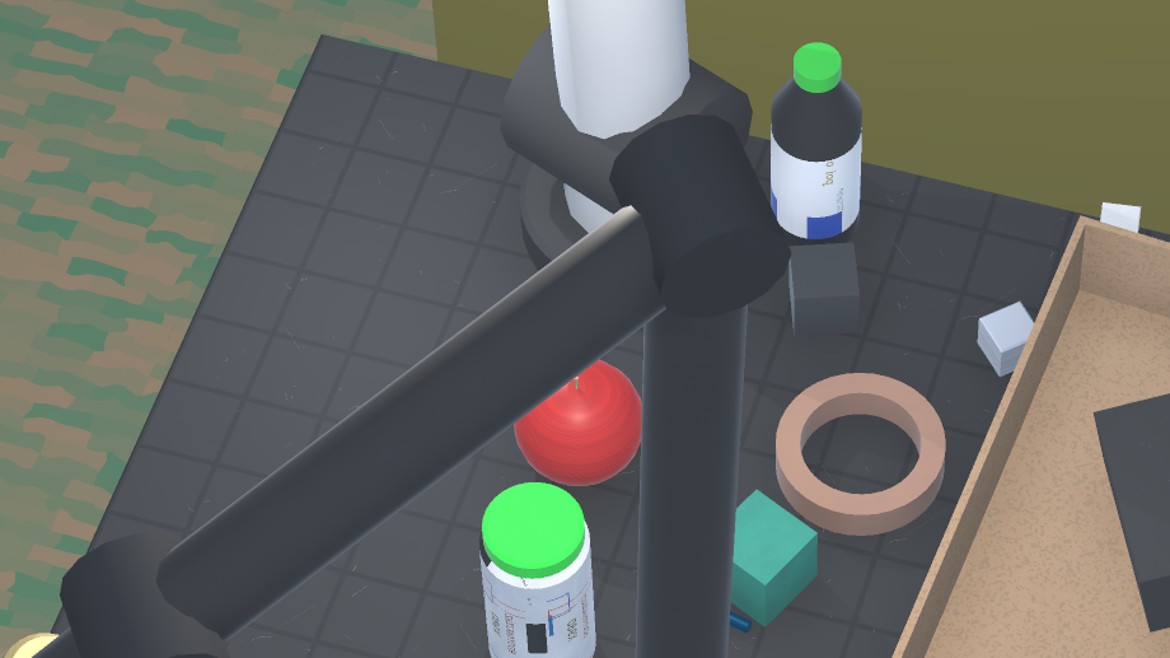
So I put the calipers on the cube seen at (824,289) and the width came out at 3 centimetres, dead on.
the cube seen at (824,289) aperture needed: 3 centimetres.
